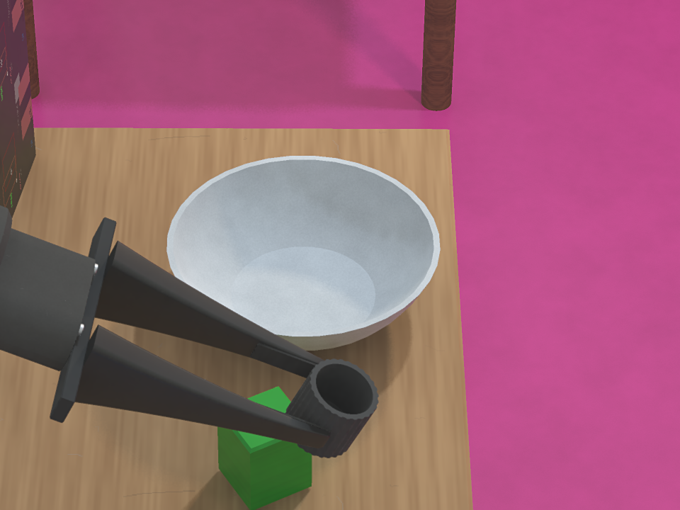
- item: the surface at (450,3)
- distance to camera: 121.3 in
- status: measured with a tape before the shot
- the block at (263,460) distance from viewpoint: 60.8 in.
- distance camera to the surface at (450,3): 121.3 in.
